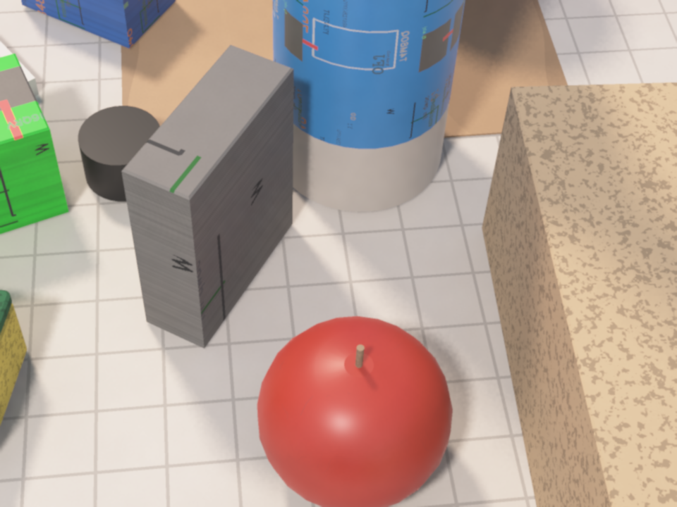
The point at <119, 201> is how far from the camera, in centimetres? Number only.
51
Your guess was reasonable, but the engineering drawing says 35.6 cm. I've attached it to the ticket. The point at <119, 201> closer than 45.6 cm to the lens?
yes
